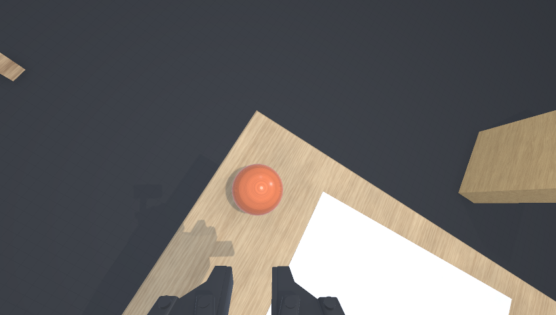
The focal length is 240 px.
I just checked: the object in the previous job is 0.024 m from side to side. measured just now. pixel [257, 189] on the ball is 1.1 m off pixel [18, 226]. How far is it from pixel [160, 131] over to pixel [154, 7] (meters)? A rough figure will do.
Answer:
0.58 m.
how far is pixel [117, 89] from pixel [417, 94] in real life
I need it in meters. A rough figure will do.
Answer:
1.46 m.
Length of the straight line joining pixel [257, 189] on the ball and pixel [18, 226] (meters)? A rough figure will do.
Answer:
1.1 m.
